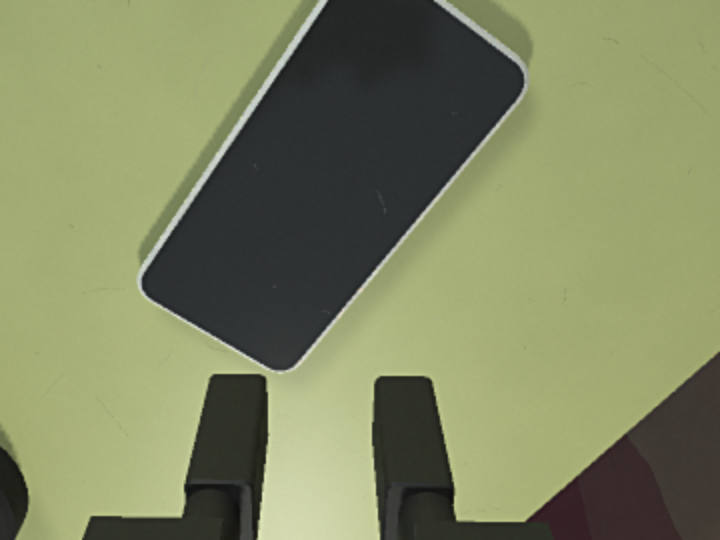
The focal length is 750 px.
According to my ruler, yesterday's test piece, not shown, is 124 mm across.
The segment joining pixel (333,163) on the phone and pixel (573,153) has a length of 90 mm.
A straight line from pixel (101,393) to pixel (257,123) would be 148 mm long.
